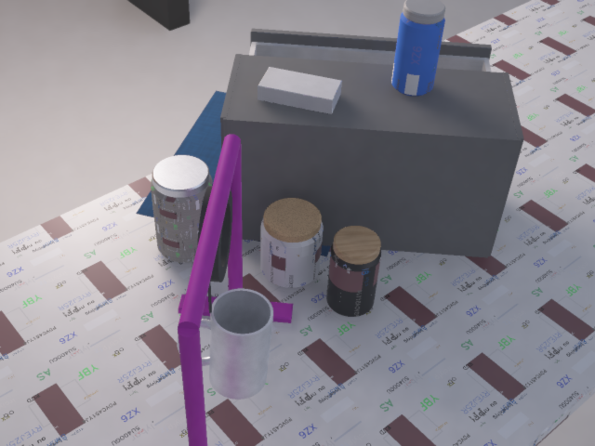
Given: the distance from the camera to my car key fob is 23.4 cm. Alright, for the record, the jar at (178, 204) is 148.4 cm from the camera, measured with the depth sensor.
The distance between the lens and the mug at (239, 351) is 114.6 cm.
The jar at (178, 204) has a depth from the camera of 148.4 cm.
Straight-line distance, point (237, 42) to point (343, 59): 276.2 cm.
